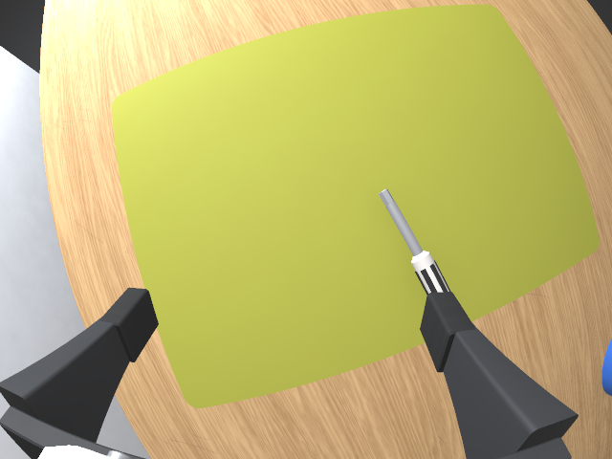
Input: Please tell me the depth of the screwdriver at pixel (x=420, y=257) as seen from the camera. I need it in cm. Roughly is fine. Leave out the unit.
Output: 20
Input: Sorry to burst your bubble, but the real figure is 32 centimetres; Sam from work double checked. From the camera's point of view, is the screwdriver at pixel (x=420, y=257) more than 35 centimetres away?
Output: No
